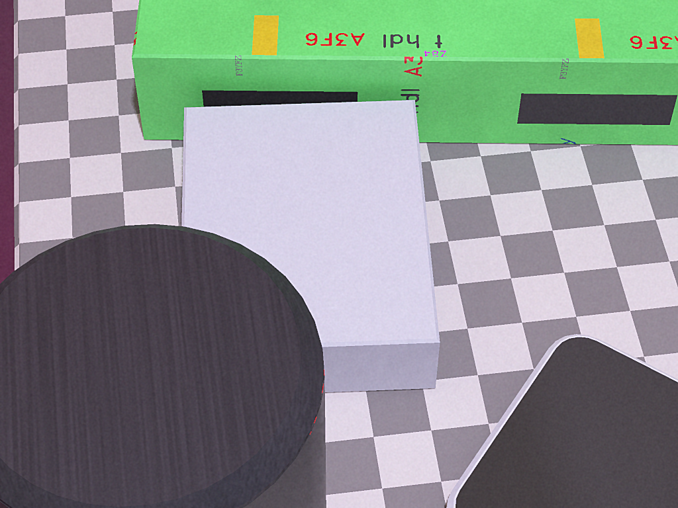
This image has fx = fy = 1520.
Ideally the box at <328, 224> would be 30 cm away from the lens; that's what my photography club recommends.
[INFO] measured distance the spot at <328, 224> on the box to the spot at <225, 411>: 15 cm.
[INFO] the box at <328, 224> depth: 41 cm.
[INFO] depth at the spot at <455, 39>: 43 cm.
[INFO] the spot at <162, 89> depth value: 44 cm.
